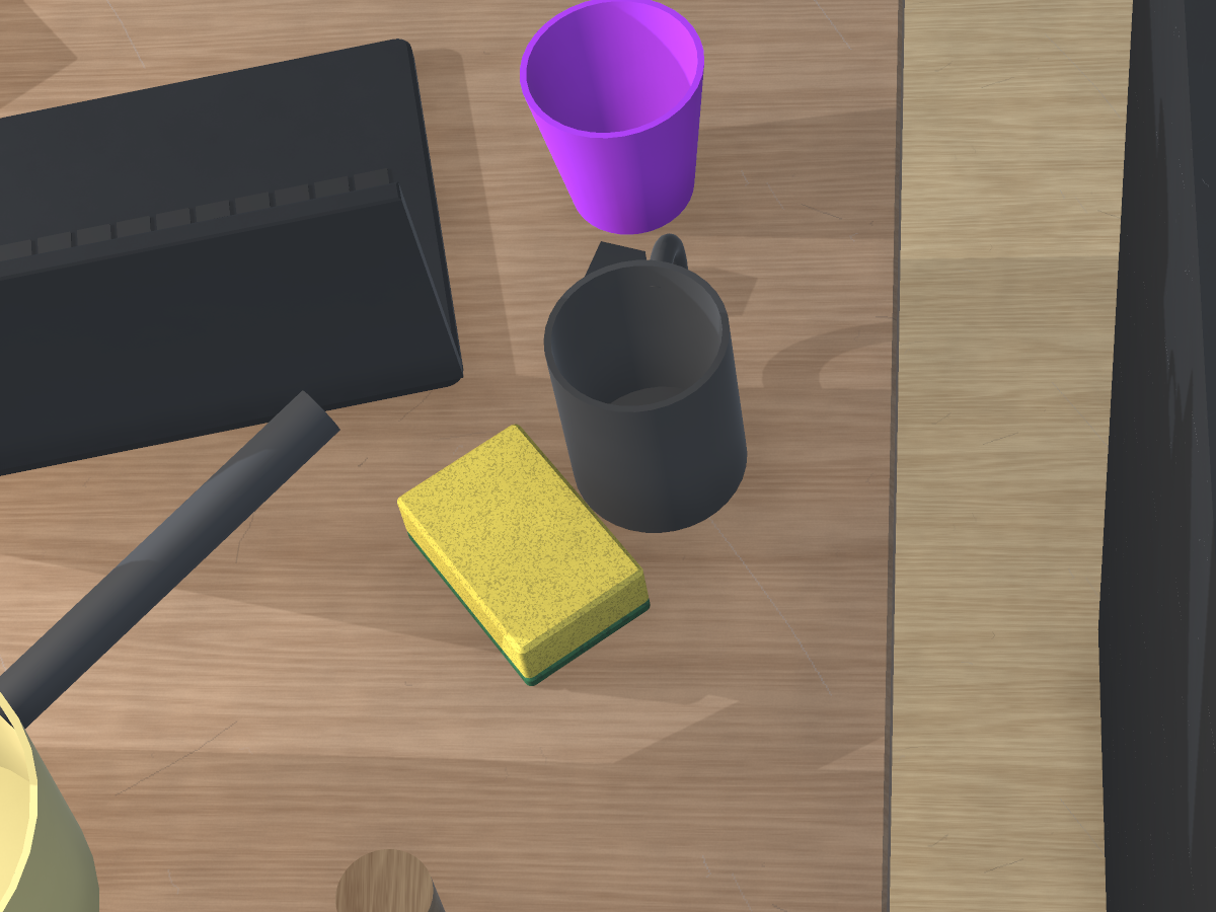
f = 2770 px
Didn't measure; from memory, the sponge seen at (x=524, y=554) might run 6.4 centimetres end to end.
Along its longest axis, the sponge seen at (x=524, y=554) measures 10 centimetres.
